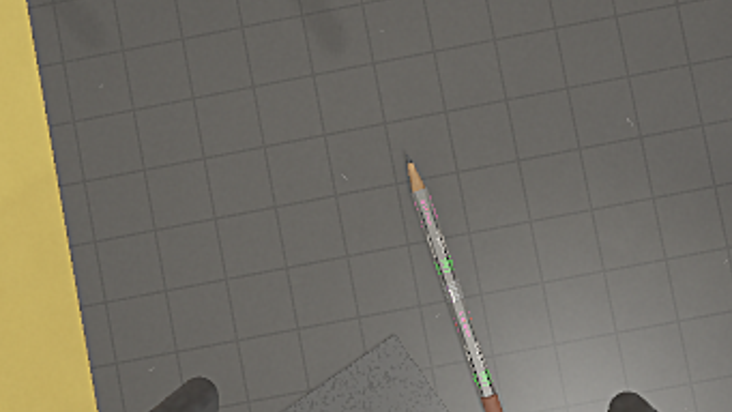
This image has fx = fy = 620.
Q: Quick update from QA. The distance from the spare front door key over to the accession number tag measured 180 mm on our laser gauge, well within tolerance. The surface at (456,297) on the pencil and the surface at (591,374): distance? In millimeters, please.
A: 84 mm
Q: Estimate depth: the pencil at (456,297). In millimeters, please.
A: 322 mm
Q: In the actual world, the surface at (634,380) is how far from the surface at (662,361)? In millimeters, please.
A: 18 mm
